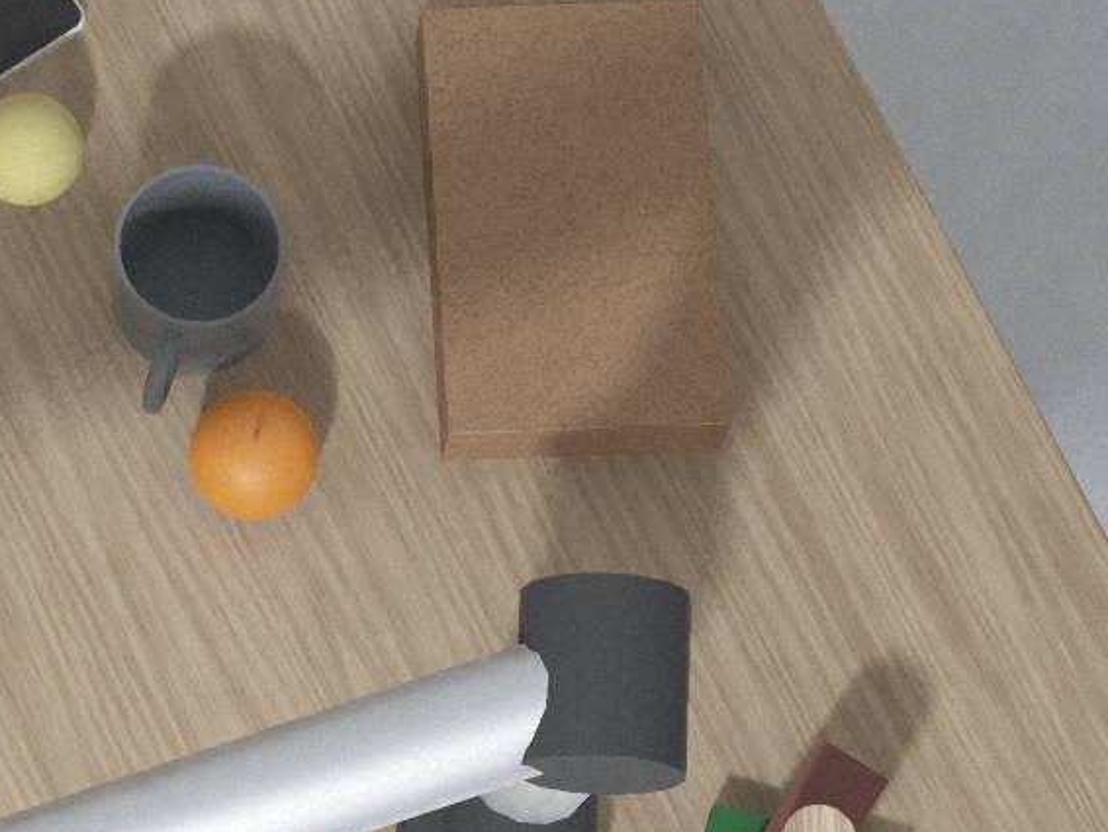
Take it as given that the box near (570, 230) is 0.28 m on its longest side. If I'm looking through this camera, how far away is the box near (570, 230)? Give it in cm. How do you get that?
Real size = 28.0 cm (from the question)
Endpoints: (558, 4), (587, 455)
Apparent size = √((587 − 558)² + (455 − 4)²) = 452 px
Focal length ≈ 5500 px
Depth = focal length × real size ÷ apparent size = 5500 × 28.0 ÷ 452 = 340.7 cm
